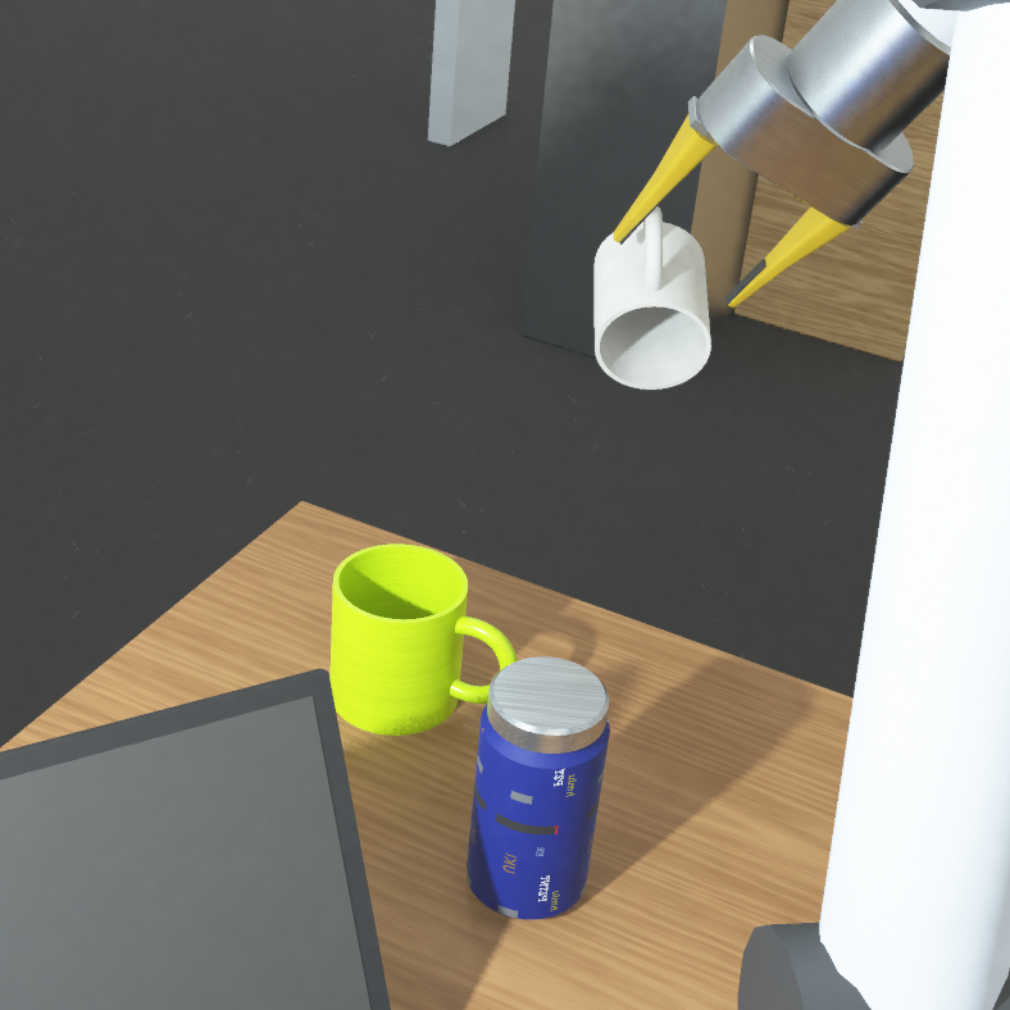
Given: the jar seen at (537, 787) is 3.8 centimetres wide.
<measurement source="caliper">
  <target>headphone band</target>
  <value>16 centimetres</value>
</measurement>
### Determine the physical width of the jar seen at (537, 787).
The jar seen at (537, 787) has a width of 3.8 centimetres.

